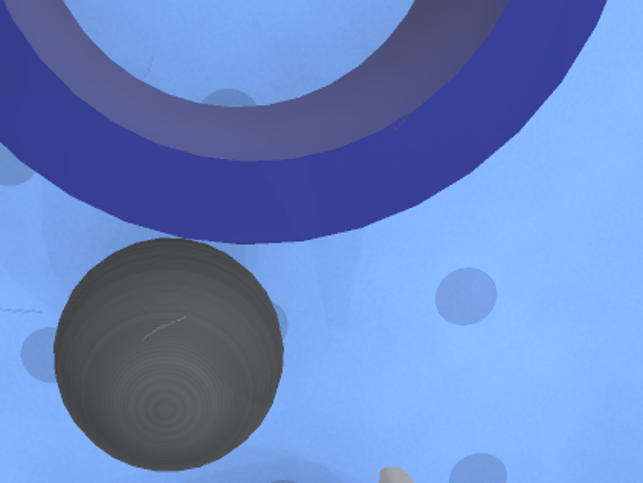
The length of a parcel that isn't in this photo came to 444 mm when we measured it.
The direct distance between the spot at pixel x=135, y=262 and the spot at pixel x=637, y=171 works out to 105 mm.
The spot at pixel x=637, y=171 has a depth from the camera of 182 mm.
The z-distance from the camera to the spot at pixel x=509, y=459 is 200 mm.
